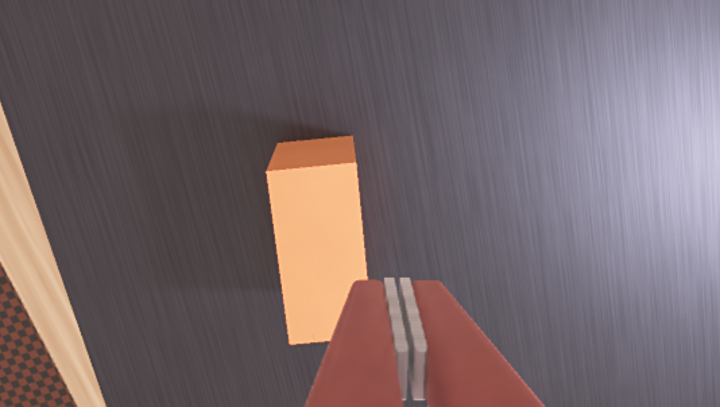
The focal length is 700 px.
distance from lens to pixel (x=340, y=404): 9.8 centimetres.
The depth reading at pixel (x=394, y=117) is 42.1 centimetres.
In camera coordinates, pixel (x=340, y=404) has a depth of 9.8 centimetres.
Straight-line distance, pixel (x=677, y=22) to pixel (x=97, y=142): 34.7 centimetres.
